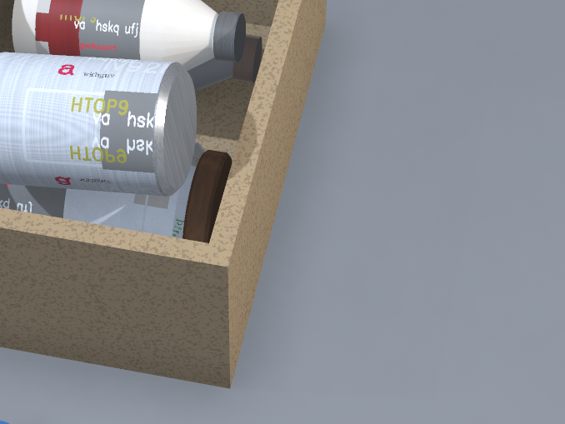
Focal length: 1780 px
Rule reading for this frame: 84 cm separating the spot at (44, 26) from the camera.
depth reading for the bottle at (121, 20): 83.2 cm.
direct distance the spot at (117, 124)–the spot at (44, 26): 12.3 cm.
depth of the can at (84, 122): 74 cm.
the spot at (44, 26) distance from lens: 84 cm.
